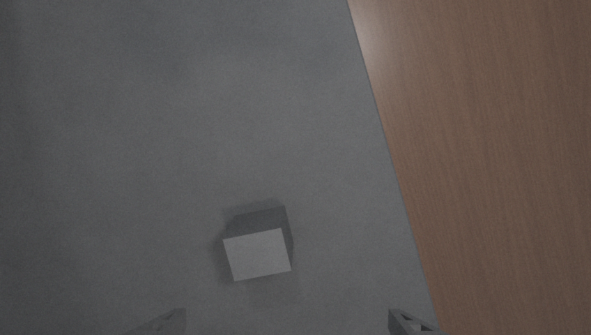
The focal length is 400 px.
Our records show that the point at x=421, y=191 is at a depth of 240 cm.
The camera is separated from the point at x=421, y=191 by 240 cm.
